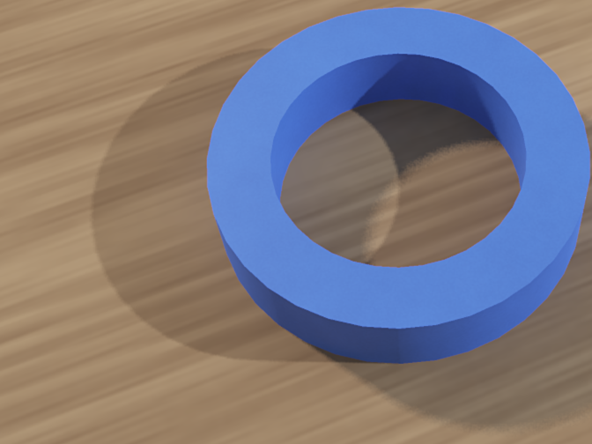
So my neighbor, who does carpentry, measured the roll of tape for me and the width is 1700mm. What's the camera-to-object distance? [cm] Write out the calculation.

1700mm can't be right, so I'll go by the picture.
Physical size ≈ 11.2 cm
Edge pixels: (210, 147), (580, 221)
Size in the image = √((580 - 210)² + (221 - 147)²) = 377 px
Focal length ≈ 1170 px
Depth = focal length · physical size / size in the image = 1170 · 11.2 / 377 = 34.8 cm
